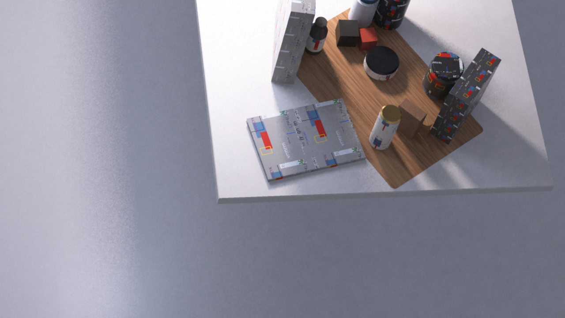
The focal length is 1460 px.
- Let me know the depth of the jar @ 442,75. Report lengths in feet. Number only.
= 11.6
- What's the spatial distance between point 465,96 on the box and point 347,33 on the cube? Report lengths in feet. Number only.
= 1.2
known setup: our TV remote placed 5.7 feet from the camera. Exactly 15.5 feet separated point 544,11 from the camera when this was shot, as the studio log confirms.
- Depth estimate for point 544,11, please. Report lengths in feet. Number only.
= 15.5
